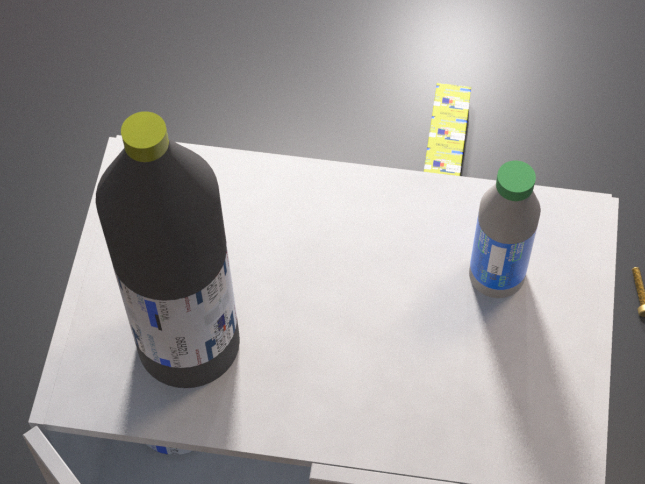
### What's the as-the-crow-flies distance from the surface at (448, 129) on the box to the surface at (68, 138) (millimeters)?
517 millimeters

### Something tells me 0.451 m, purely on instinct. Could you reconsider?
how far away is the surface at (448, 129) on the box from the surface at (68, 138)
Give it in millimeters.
517 millimeters

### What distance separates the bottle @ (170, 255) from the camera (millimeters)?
953 millimeters

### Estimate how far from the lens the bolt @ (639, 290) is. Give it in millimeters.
1708 millimeters

